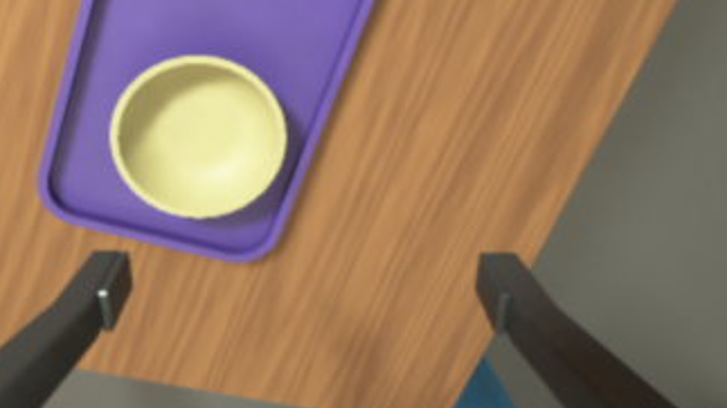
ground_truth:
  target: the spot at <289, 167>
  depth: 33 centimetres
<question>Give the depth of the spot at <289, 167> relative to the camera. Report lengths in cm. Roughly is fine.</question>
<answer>That's 33 centimetres.</answer>
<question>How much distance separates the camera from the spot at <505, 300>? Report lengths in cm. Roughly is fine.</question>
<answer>It's 15 centimetres away.</answer>
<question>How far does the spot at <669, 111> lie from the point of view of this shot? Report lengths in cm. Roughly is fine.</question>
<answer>It's 156 centimetres away.</answer>
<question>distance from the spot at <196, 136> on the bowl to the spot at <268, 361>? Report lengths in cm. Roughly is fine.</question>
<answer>It comes to 18 centimetres.</answer>
